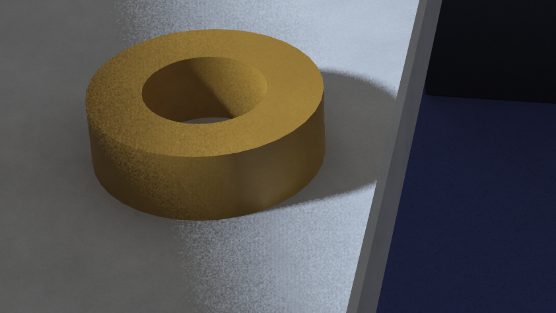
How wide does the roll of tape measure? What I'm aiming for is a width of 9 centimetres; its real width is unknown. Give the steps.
Distance ≈ 43.1 cm
Opposite edges: (88, 131), (324, 118)
Apparent size = √((324 − 88)² + (131 − 118)²) = 236 px
Focal length ≈ 1720 px
True size = distance × apparent size ÷ focal length = 43.1 × 236 ÷ 1720 = 5.9 cm
